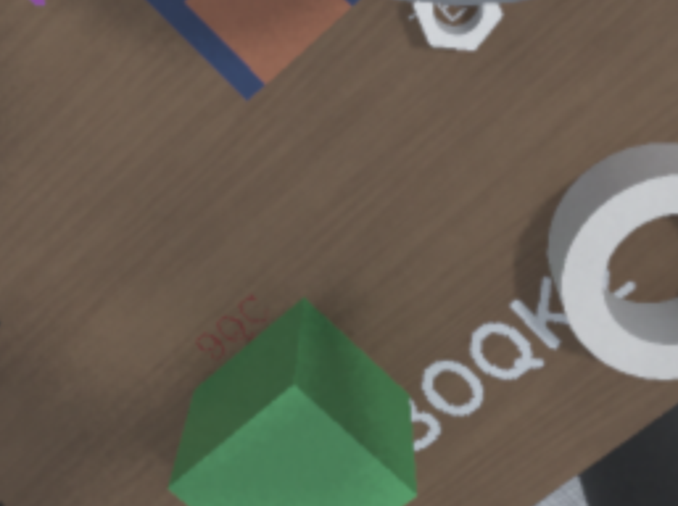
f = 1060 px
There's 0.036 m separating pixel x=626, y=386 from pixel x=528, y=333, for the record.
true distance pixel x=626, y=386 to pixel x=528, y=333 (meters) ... 0.036
